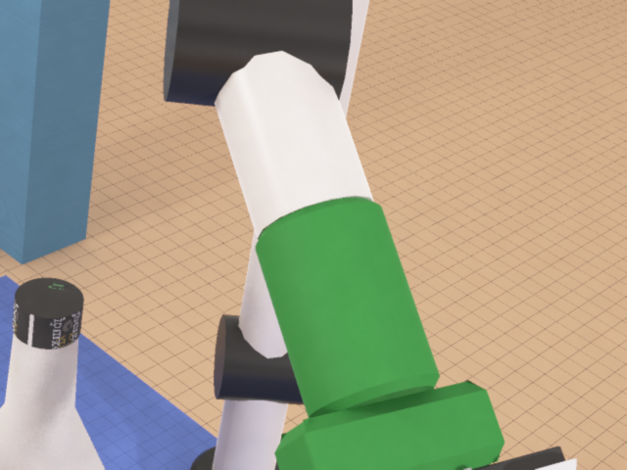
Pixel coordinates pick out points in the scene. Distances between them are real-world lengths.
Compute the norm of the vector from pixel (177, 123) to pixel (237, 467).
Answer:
Roughly 1.851 m.
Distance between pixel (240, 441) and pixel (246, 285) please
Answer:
About 0.11 m.
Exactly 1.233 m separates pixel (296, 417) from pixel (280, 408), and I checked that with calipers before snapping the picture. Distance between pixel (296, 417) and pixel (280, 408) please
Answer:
It's 1.233 m.
